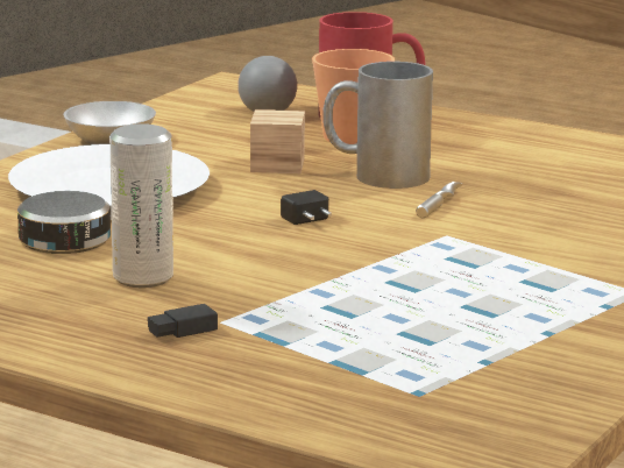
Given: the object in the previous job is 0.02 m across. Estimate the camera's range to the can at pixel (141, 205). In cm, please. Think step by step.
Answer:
True span: about 5.2 cm
Edge pixels: (110, 205), (171, 205)
Span in pixels = 171 - 110 = 61 px
Focal length: about 1950 px
Distance = focal length * true span / span in pixels = 1950 * 5.2 / 61 = 166.2 cm
